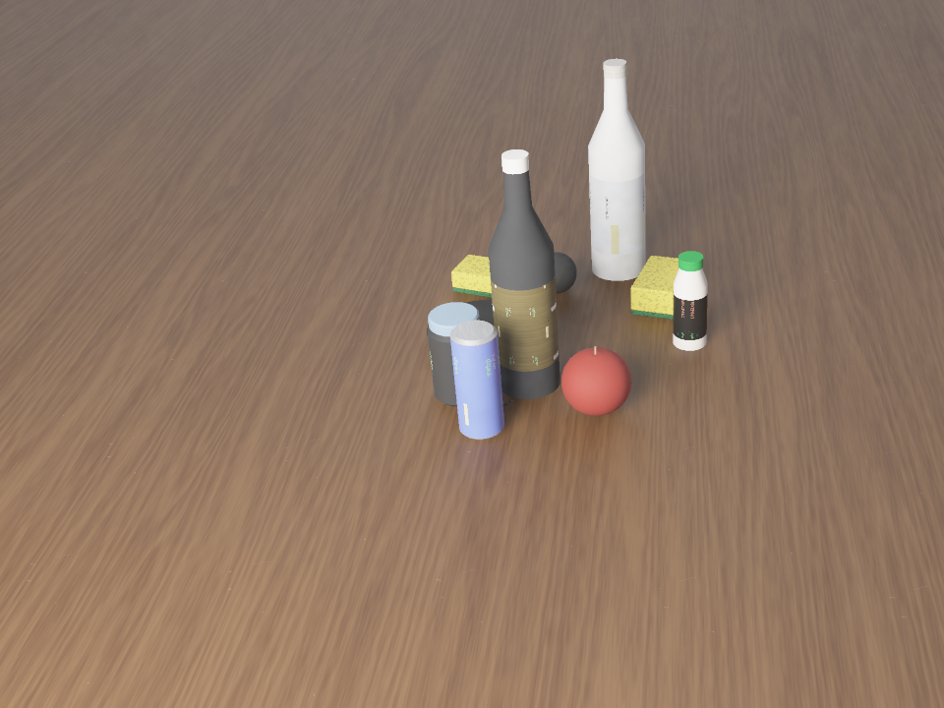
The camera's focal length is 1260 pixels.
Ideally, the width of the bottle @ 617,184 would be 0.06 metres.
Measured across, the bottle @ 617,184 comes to 0.07 metres.
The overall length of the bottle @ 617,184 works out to 0.31 metres.
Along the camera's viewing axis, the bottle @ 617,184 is 1.68 metres out.
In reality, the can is 0.05 metres wide.
